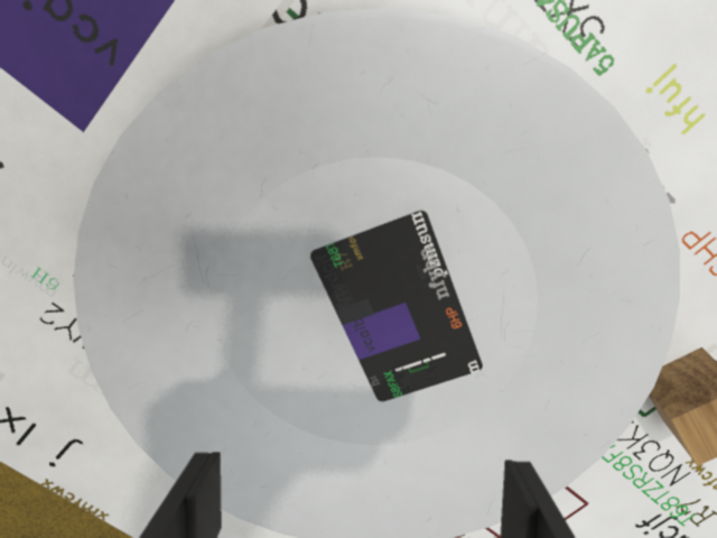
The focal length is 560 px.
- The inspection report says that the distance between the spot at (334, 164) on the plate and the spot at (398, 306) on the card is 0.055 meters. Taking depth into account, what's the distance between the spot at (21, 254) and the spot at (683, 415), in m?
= 0.234
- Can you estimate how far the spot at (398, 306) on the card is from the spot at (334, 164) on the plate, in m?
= 0.055
